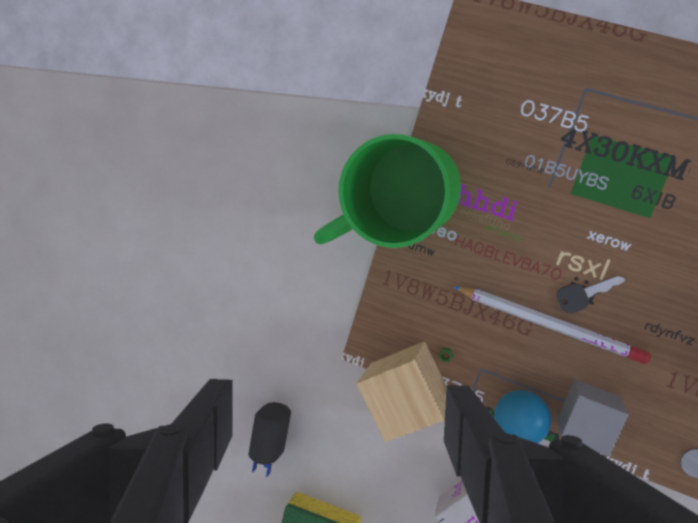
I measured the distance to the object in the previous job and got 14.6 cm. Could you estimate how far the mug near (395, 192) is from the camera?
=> 44.2 cm
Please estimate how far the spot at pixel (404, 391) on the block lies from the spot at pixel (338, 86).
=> 88.1 cm
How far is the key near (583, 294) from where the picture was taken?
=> 41.7 cm
